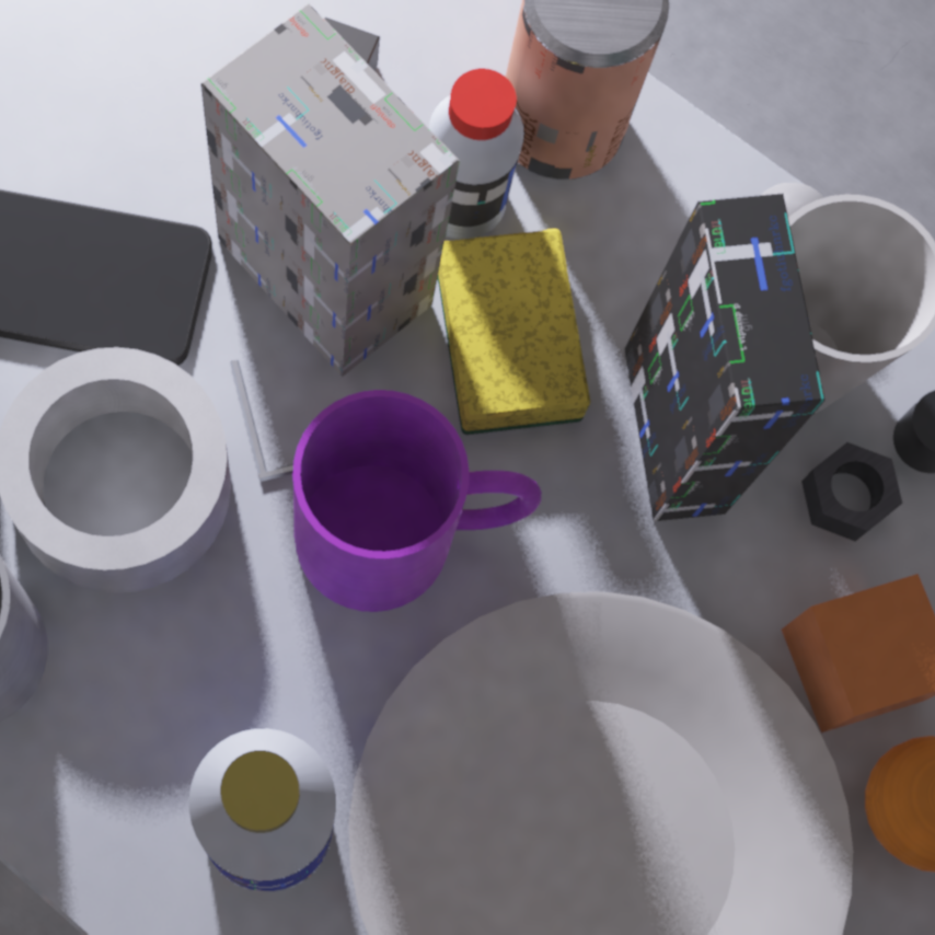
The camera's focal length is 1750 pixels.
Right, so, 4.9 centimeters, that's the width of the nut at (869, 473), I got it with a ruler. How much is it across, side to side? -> 4.9 centimeters
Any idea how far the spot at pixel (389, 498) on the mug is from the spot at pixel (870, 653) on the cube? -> ~23.2 centimeters
